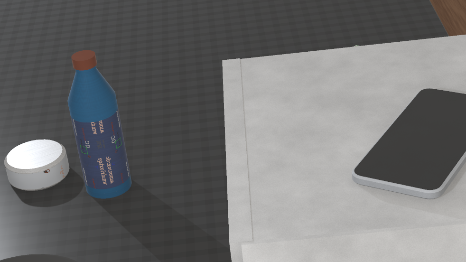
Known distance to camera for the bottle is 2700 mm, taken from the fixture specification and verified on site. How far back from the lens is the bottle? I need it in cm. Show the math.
Distance ≈ 270.0 cm (your figure)
Answer: 270.0 cm
